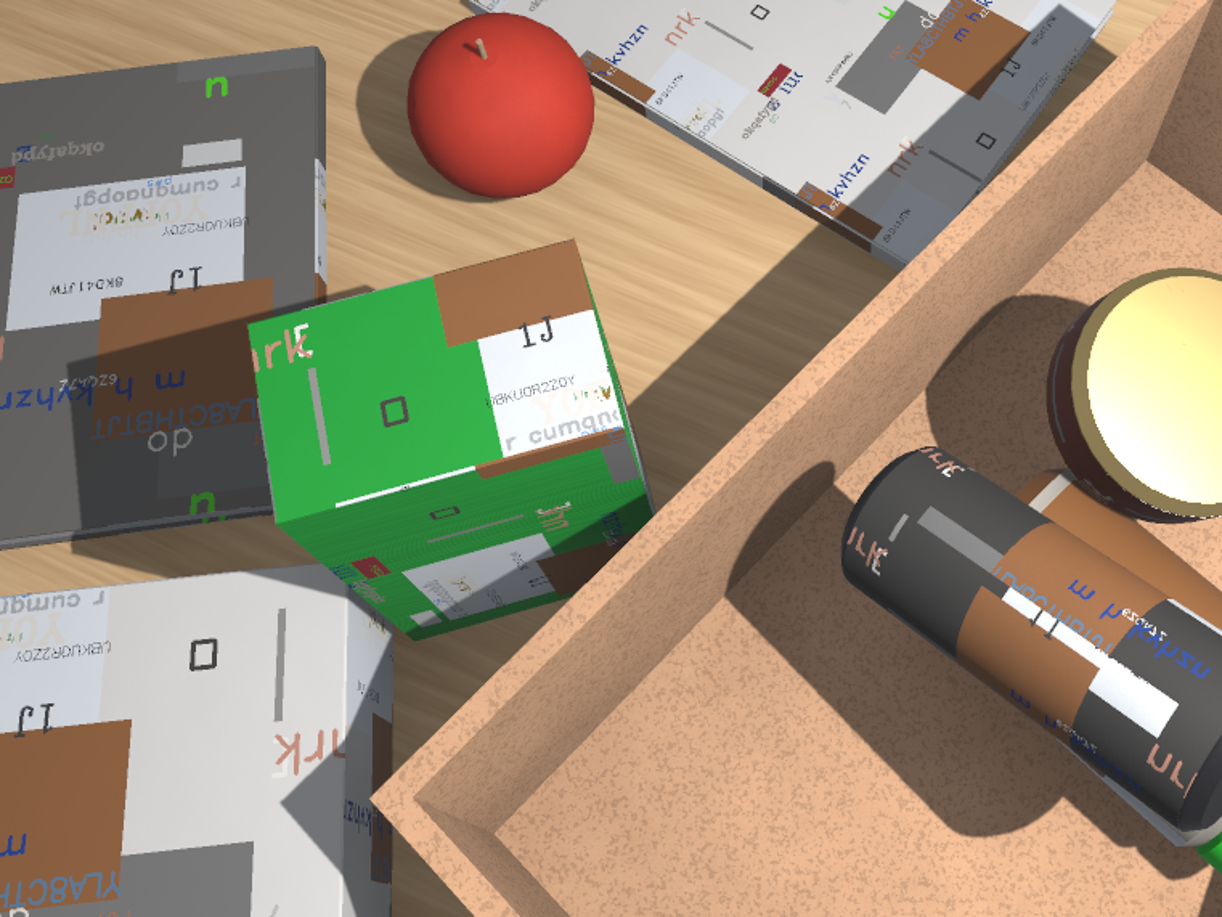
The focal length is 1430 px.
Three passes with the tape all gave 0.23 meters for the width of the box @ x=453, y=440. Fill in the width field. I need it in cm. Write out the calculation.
Physical span = 23.0 cm (from the question)
No estimate is needed, so the answer is 23.0 cm.
